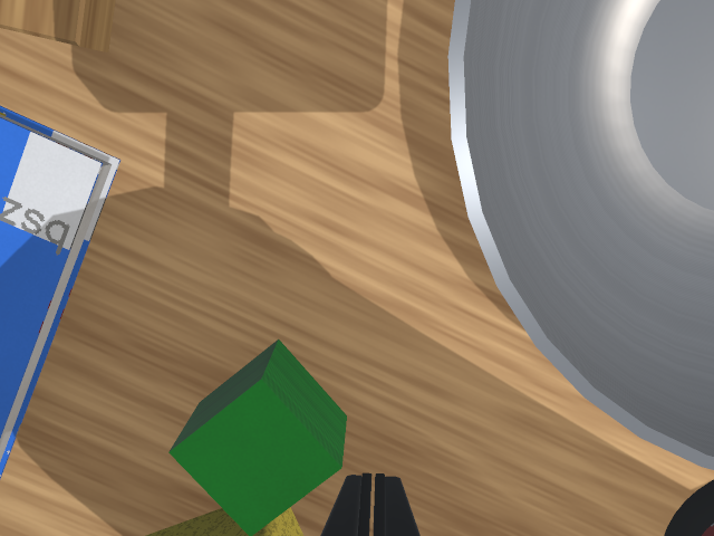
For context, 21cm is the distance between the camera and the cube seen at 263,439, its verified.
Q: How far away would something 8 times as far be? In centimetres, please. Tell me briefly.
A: That comes to 168cm.
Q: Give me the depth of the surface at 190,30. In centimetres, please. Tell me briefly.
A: 22.1cm from the camera.
